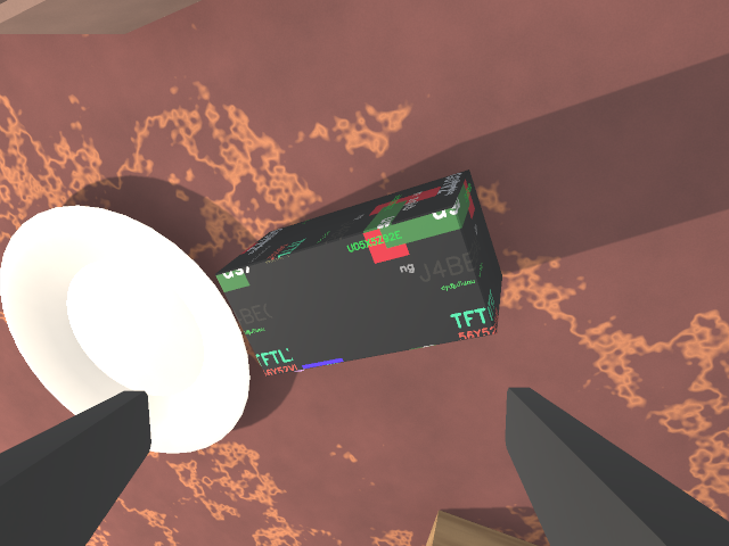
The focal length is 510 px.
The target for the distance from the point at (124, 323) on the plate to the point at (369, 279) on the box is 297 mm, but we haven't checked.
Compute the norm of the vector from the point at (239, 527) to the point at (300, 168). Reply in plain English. I'd say 333 mm.
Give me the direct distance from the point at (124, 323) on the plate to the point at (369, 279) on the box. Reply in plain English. I'd say 234 mm.
